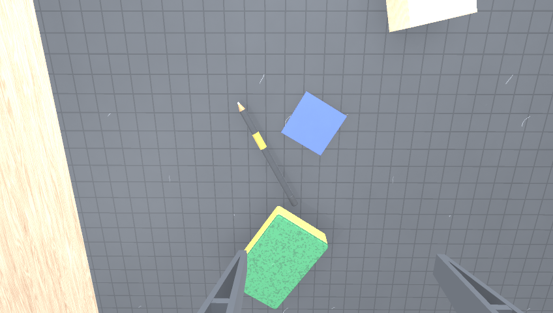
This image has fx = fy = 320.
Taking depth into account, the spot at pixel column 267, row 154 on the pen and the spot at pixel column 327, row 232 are 0.13 m apart.
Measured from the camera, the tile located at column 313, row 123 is 0.36 m away.
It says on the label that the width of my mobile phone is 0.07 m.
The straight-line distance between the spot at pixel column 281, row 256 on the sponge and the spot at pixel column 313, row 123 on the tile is 0.16 m.
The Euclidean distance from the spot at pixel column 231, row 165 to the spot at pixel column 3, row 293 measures 1.46 m.
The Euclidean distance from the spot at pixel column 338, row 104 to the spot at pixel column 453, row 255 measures 0.25 m.
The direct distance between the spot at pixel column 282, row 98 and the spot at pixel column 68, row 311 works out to 1.44 m.
